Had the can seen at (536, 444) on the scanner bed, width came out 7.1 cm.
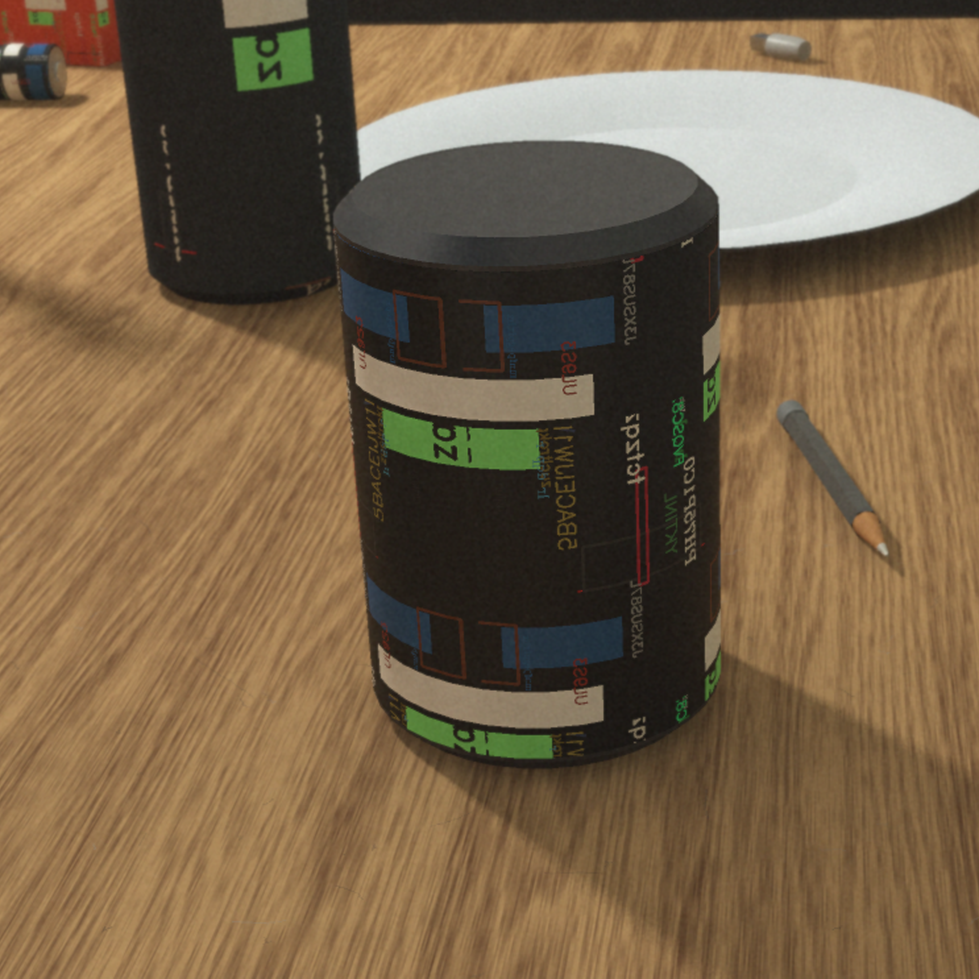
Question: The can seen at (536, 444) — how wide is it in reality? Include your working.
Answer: True size ≈ 7.1 cm (from the question)
There's nothing to calculate: the width is 7.1 cm.
